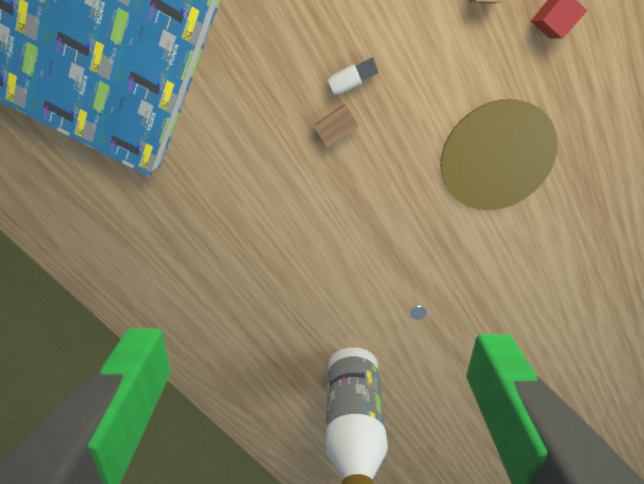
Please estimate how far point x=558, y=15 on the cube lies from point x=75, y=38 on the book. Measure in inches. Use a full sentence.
In the real scene, point x=558, y=15 on the cube and point x=75, y=38 on the book are separated by 14.5 in, point to point.
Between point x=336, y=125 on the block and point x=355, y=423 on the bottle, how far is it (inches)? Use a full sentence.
The vector from point x=355, y=423 on the bottle to point x=336, y=125 on the block has a length of 11.1 in.
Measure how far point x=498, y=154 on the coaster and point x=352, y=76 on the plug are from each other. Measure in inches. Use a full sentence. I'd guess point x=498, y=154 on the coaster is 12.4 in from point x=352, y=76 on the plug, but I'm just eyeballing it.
The straight-line distance between point x=498, y=154 on the coaster and point x=352, y=76 on the plug is 5.9 in.
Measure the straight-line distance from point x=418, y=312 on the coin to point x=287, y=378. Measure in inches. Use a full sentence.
Taking depth into account, point x=418, y=312 on the coin and point x=287, y=378 are 7.6 in apart.
